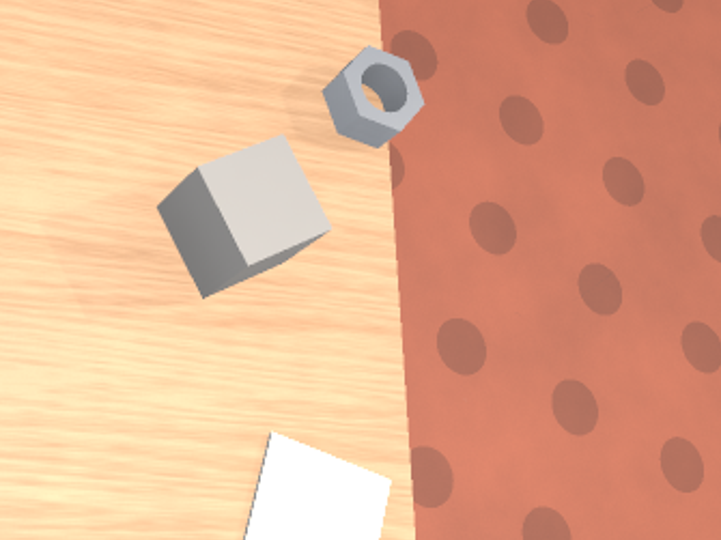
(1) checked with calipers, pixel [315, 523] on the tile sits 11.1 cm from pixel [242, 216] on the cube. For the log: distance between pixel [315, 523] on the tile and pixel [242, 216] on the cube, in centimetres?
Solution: 11.1
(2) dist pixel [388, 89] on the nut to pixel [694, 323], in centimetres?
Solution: 17.4
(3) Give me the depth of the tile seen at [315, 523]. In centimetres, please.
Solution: 41.1
